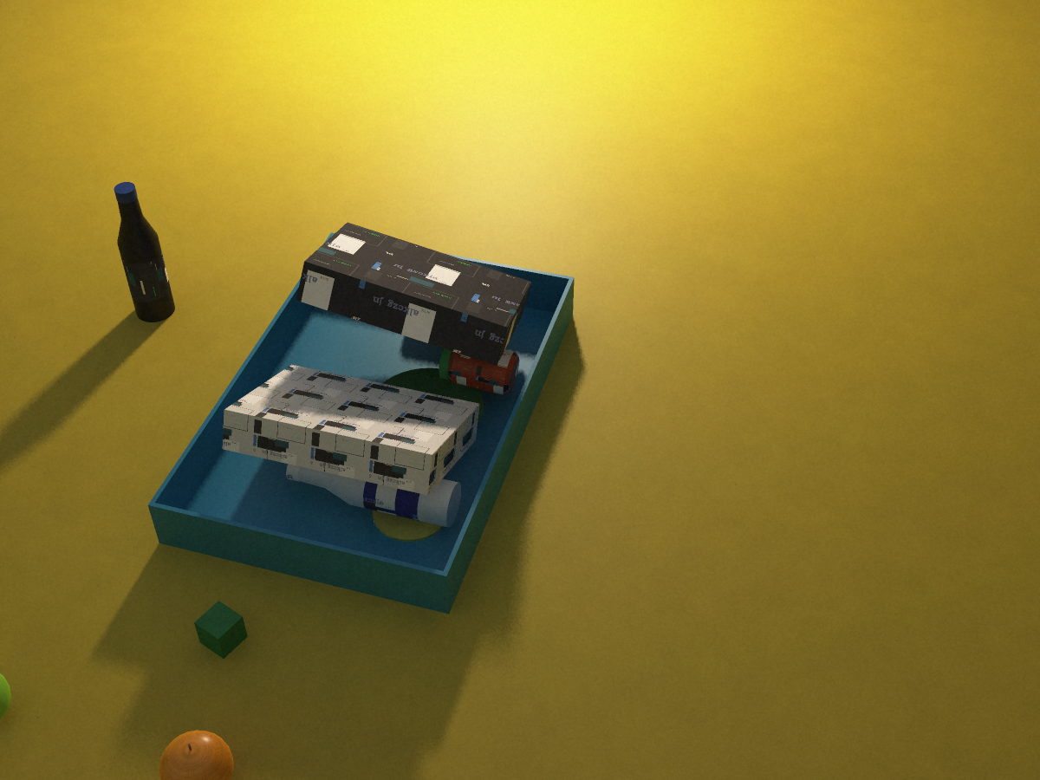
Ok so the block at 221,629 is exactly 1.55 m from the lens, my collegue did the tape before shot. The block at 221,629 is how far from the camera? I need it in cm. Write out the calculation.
Distance from the camera ≈ 155.0 cm (your figure)
So the depth is 155.0 cm.
